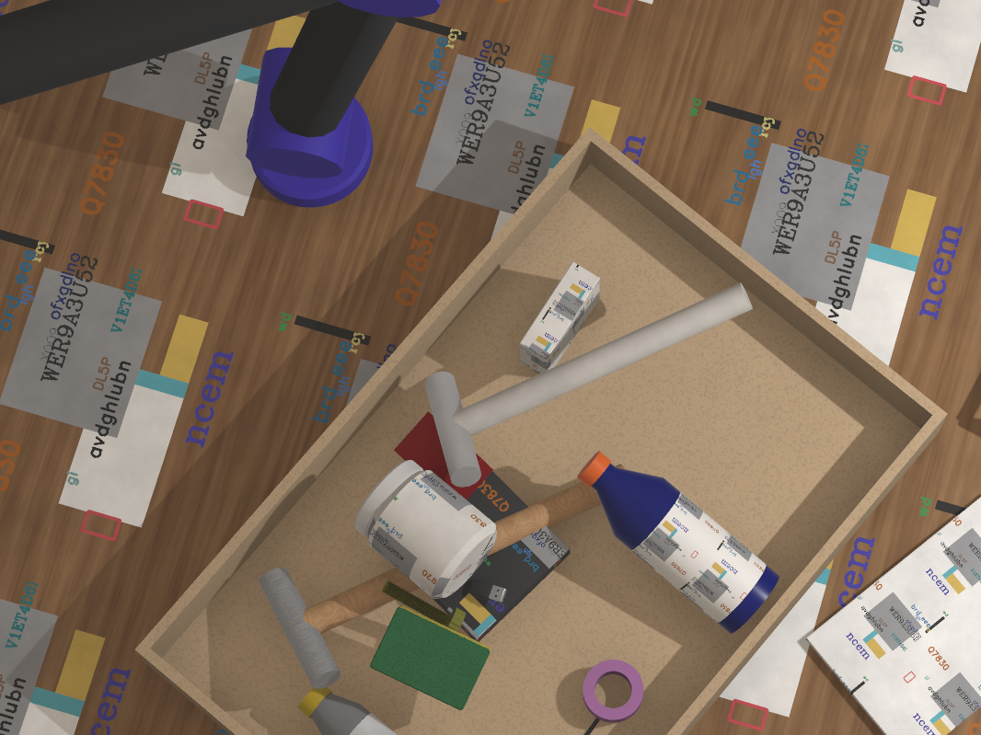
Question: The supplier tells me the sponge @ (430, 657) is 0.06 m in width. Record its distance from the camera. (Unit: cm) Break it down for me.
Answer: Actual span ~ 6.0 cm (from the question)
Endpoints: (415, 688), (445, 626)
Span in the image = sqrt((445 - 415)**2 + (688 - 626)**2) = 69 px
Focal length ~ 3710 px
Depth = focal length * actual span / span in the image = 3710 * 6.0 / 69 = 322.6 cm
